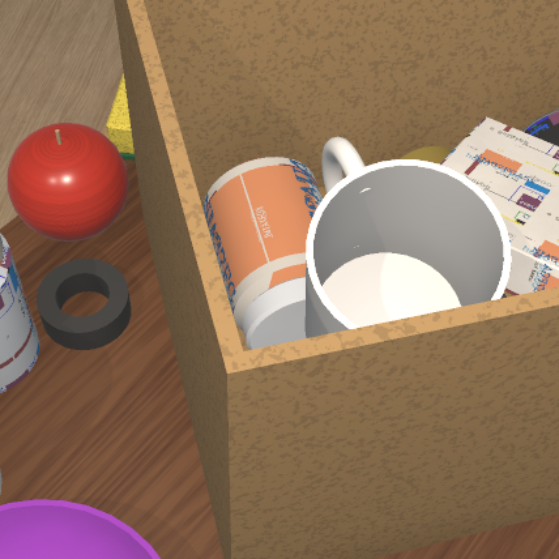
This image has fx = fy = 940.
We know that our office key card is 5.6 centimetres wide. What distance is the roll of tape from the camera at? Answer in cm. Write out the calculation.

Actual span ≈ 5.2 cm
Edges: (42, 318), (126, 290)
Span in pixels = √((126 - 42)² + (318 - 290)²) = 89 px
Distance from the camera = focal length · actual span / span in pixels = 940 · 5.2 / 89 = 54.9 cm
